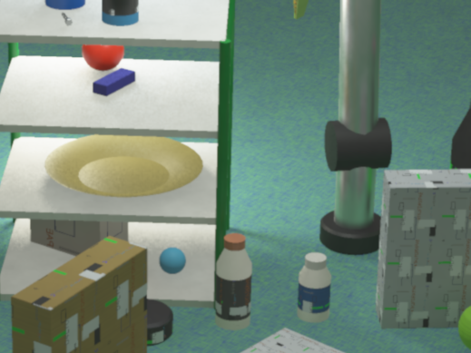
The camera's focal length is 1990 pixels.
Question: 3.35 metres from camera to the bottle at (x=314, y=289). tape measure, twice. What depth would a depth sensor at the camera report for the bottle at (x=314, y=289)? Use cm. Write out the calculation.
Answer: Depth = 335.0 cm (given)
Answer: 335.0 cm
